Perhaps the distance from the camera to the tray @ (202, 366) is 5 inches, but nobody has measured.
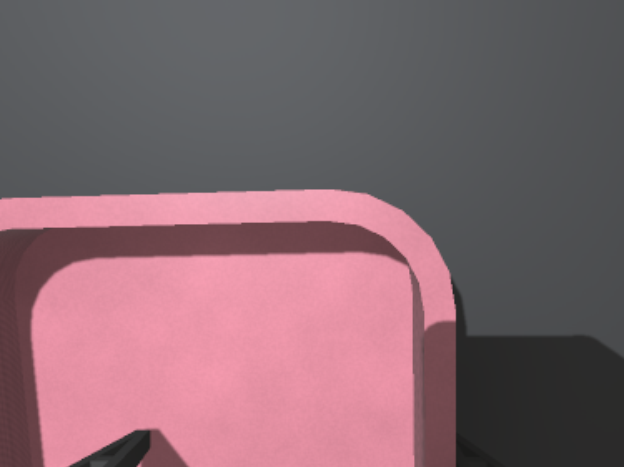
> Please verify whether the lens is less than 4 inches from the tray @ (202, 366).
No.
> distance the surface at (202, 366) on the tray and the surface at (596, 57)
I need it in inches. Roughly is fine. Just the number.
5
